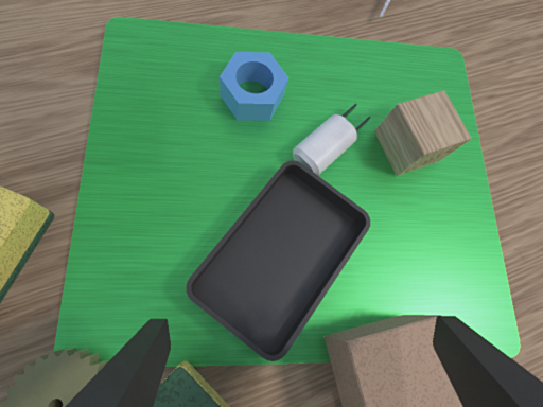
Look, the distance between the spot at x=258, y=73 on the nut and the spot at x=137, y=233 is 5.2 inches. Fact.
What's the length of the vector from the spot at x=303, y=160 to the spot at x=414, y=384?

5.2 inches

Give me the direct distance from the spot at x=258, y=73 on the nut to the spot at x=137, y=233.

5.2 inches

